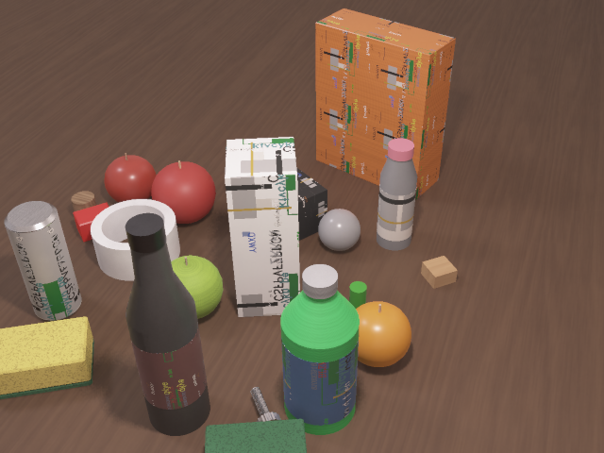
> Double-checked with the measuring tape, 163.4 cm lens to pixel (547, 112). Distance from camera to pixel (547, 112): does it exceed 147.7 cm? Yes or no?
yes
